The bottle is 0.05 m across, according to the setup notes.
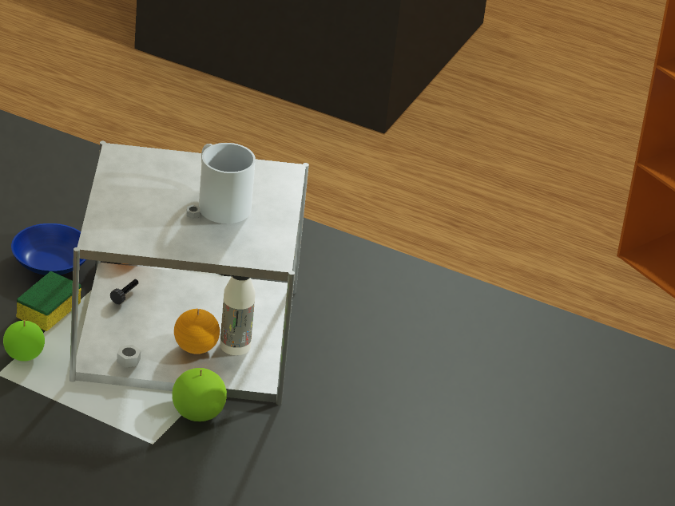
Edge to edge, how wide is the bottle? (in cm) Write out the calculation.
True size ≈ 5.0 cm (from the question)
There's nothing to calculate: the width is 5.0 cm.
